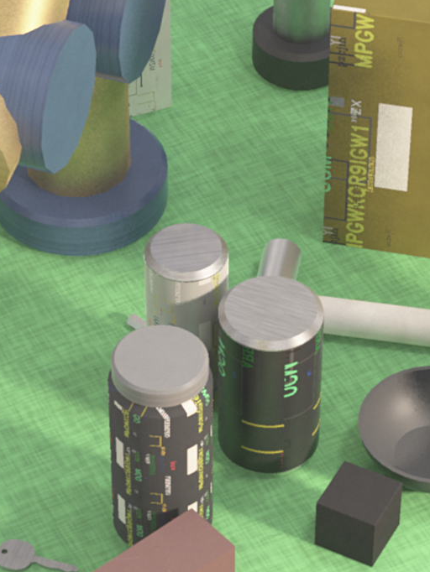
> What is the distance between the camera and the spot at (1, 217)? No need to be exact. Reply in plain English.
The camera is separated from the spot at (1, 217) by 2 metres.
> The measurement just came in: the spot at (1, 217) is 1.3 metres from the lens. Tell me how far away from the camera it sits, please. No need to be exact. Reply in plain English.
The camera is separated from the spot at (1, 217) by 1.3 metres.
